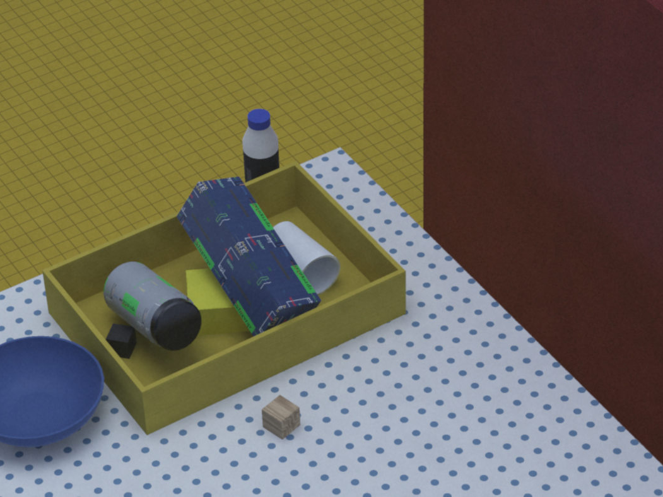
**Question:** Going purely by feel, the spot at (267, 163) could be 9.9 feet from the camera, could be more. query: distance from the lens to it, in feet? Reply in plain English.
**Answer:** The distance from the camera to the spot at (267, 163) is 10 feet.

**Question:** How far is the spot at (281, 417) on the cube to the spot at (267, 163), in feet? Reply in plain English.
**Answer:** From the spot at (281, 417) on the cube to the spot at (267, 163) it is 1.4 feet.

